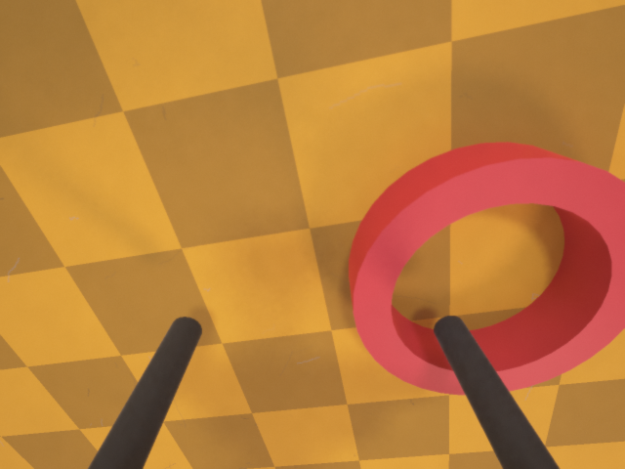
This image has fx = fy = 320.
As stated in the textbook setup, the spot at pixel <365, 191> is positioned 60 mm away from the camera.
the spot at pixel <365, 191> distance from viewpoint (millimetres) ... 60
